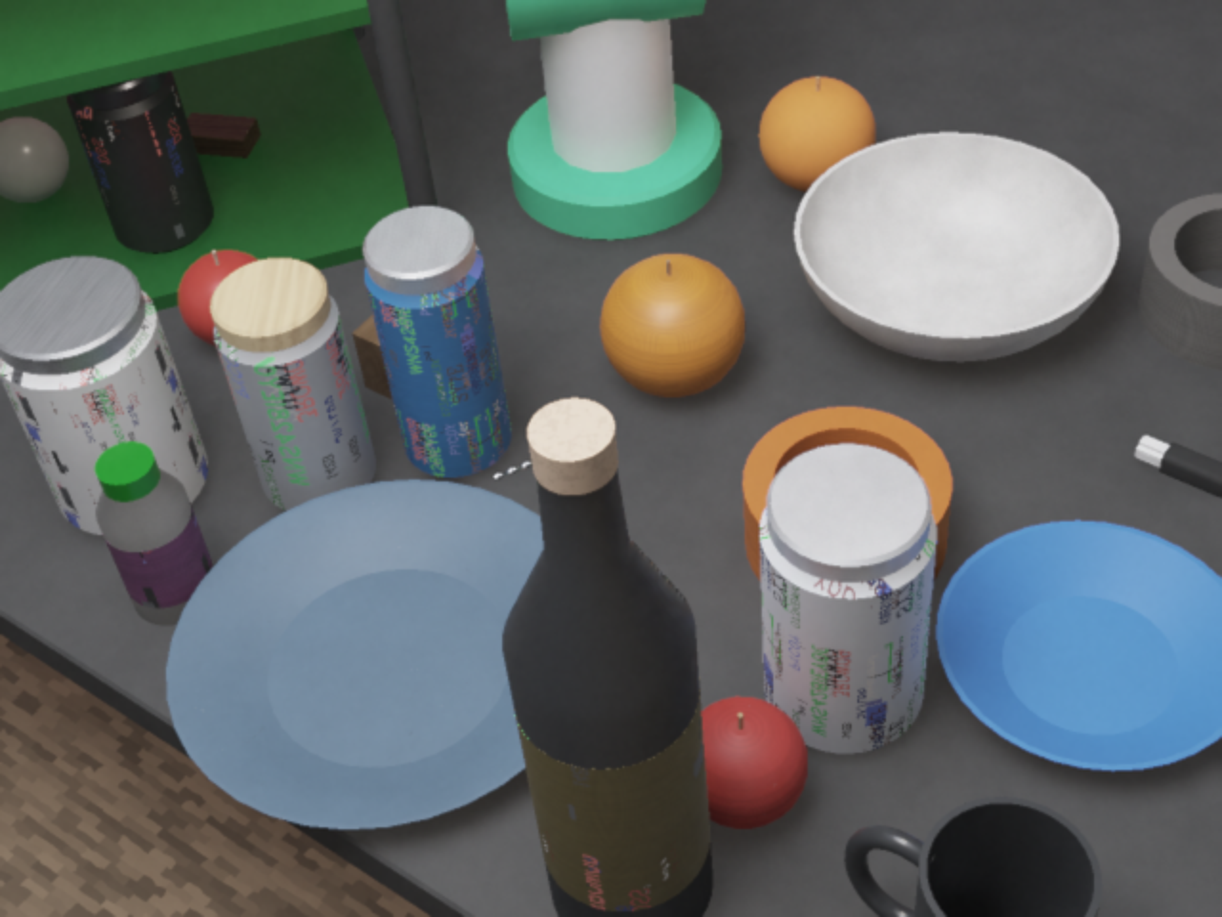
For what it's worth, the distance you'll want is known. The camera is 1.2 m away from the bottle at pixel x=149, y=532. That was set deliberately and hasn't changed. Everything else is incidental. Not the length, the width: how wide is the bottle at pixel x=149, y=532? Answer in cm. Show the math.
Depth ≈ 120.0 cm (given)
Edges: (109, 550), (193, 513)
Span in pixels = sqrt((193 - 109)^2 + (550 - 513)^2) = 92 px
Focal length ≈ 1780 px
True span = depth * span in pixels / focal length = 120.0 * 92 / 1780 = 6.2 cm
